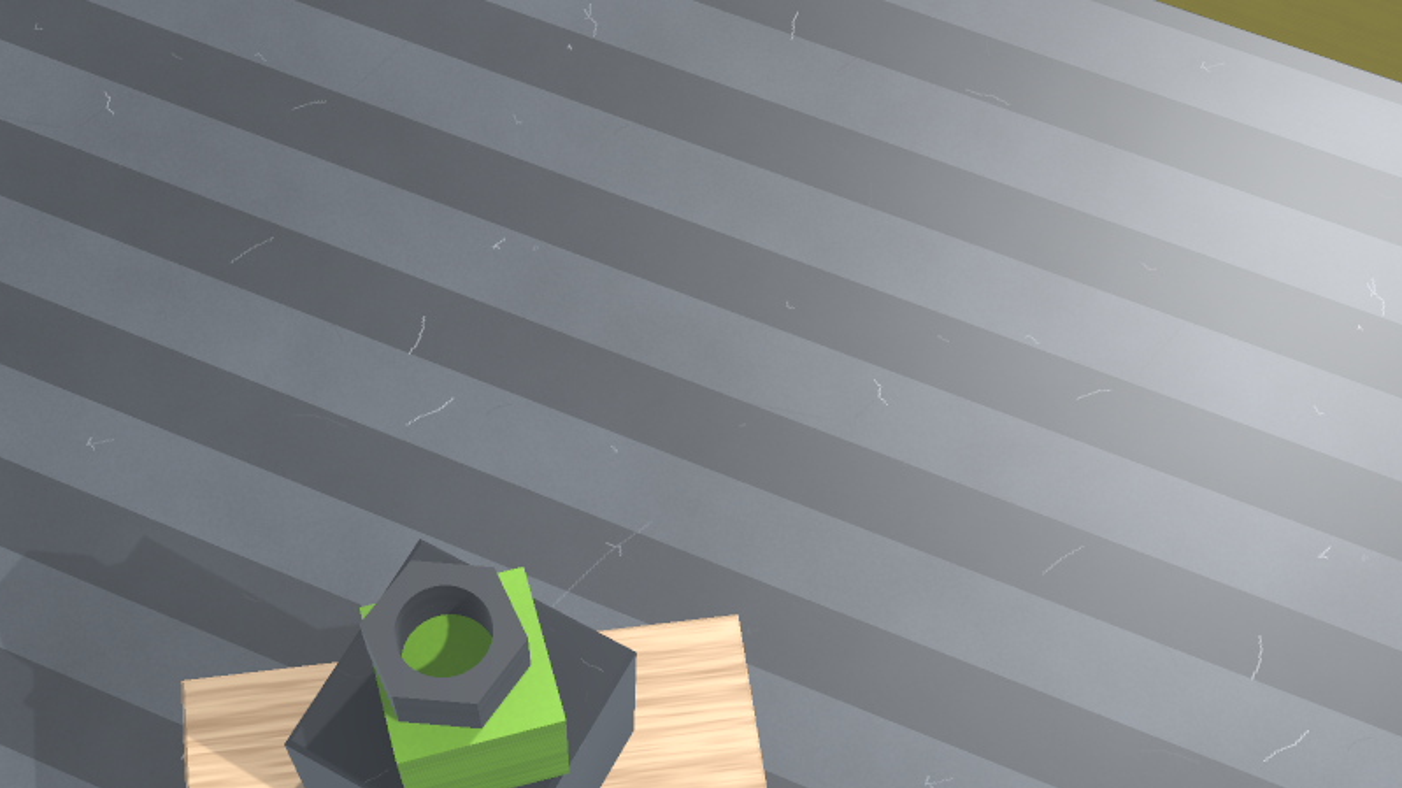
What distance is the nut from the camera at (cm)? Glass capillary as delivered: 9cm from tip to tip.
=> About 27cm.
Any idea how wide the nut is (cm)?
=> Maybe 2cm.
